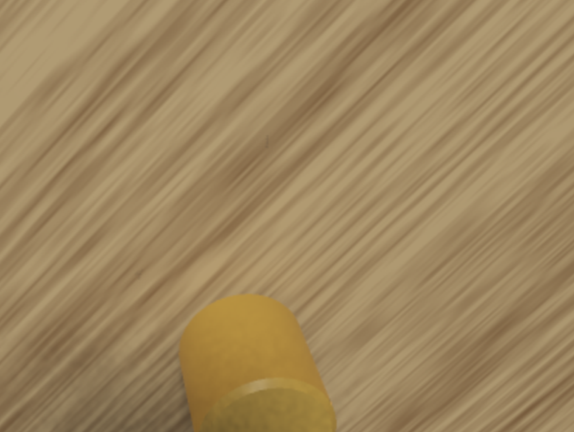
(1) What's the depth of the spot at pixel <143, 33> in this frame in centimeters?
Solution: around 17.5 centimeters
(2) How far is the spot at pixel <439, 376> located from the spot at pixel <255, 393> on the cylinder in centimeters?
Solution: around 6.9 centimeters
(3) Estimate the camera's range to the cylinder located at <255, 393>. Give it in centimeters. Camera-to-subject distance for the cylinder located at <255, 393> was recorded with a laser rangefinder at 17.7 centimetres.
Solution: 17.7 centimeters
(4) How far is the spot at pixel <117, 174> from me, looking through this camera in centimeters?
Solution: around 18.7 centimeters
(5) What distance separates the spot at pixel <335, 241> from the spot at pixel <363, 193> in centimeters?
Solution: around 1.3 centimeters
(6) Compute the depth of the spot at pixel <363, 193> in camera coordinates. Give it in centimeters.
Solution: around 20.1 centimeters
